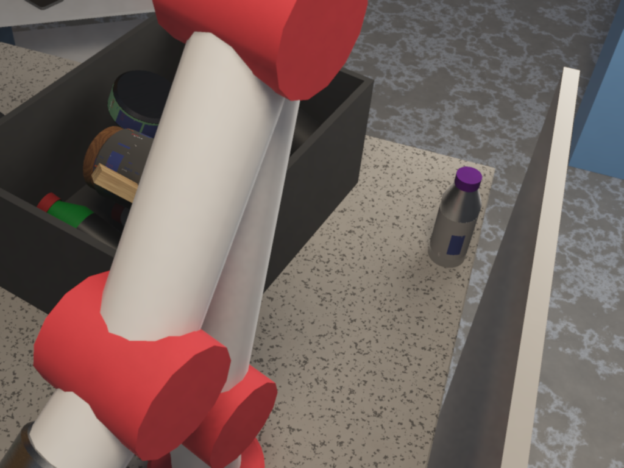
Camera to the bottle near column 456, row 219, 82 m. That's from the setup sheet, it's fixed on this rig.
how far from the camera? Roughly 0.953 m. The 82 m figure must have the wrong number or unit.
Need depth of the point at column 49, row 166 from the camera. 0.98 m
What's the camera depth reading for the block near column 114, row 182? 0.857 m
